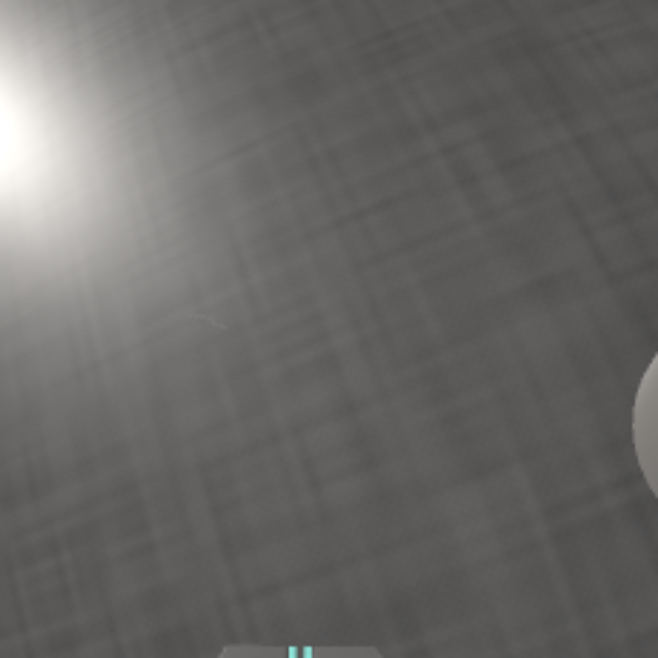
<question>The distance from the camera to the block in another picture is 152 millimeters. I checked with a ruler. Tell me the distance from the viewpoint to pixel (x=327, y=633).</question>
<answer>110 millimeters</answer>
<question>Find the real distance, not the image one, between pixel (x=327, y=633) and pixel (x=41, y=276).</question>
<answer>98 millimeters</answer>
